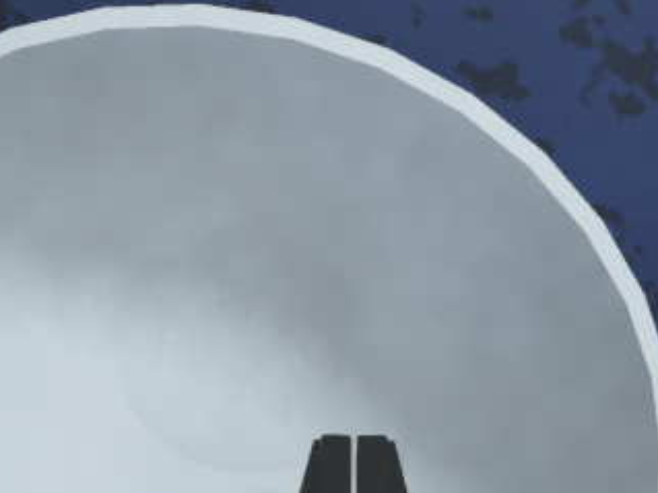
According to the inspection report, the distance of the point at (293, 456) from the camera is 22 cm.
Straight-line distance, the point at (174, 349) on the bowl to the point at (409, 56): 11.3 cm.
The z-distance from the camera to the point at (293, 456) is 22 cm.
